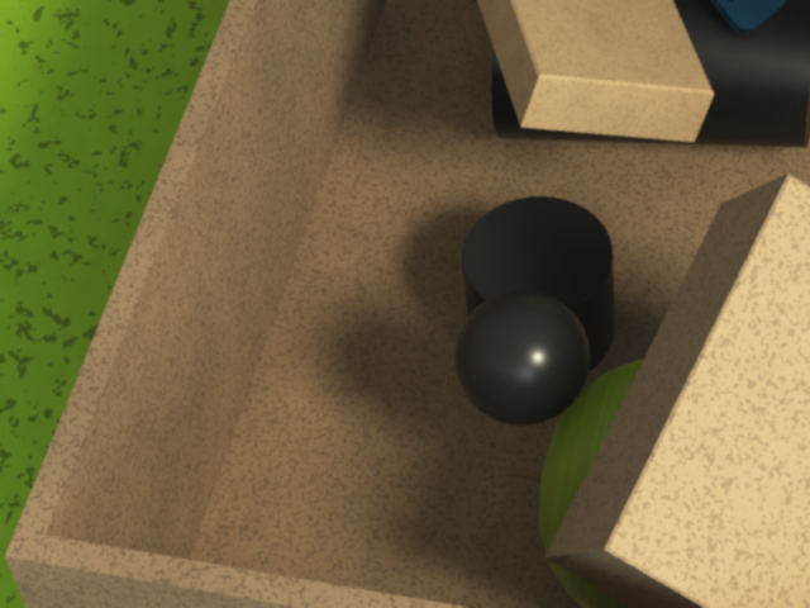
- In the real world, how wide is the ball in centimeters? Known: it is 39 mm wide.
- Using the given value, 3.9 centimeters.
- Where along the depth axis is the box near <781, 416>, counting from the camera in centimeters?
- 63.6 centimeters.
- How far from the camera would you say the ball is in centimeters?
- The depth is 69.5 centimeters.
